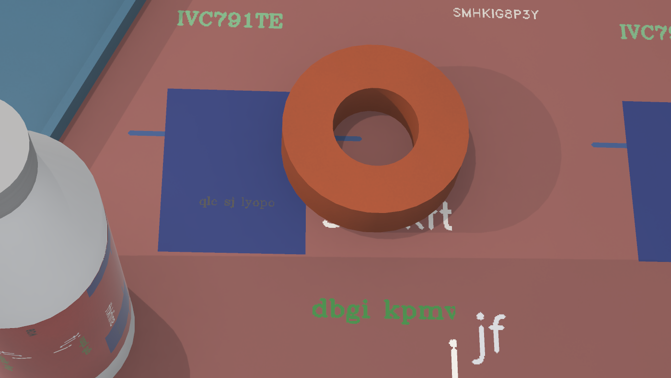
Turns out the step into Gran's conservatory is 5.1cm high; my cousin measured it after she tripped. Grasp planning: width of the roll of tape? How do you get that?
Distance from the camera ≈ 45.6 cm
Edges: (281, 134), (468, 142)
Size in the image = √((468 − 281)² + (142 − 134)²) = 187 px
Focal length ≈ 1240 px
True size = distance from the camera × size in the image ÷ focal length = 45.6 × 187 ÷ 1240 = 6.9 cm
